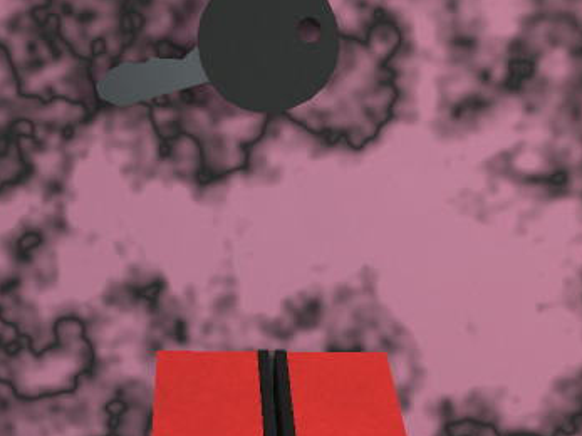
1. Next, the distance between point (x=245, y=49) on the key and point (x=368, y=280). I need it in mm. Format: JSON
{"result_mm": 44}
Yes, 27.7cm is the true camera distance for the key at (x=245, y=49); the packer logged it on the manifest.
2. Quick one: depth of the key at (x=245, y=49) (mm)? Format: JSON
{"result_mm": 277}
